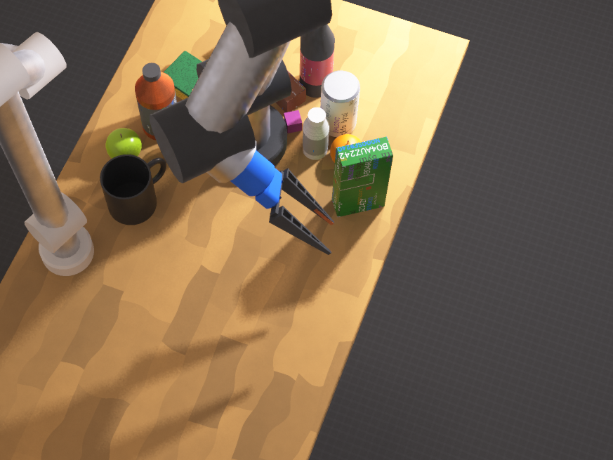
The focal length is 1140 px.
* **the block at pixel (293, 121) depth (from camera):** 2.03 meters.
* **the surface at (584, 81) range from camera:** 2.99 meters.
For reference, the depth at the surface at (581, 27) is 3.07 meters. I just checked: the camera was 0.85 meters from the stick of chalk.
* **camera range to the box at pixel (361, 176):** 1.86 meters.
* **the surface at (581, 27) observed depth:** 3.07 meters.
